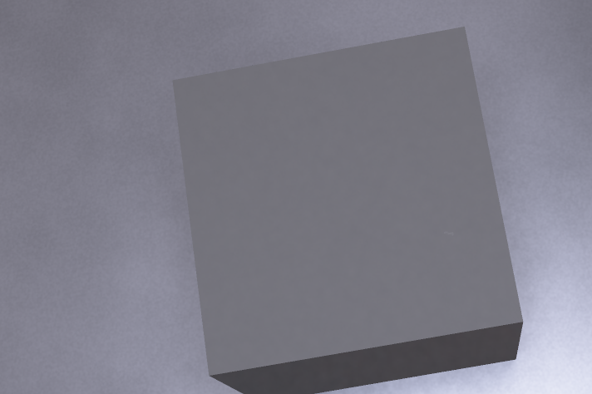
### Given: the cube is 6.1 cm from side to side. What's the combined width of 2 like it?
12.2 cm

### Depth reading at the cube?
25.9 cm

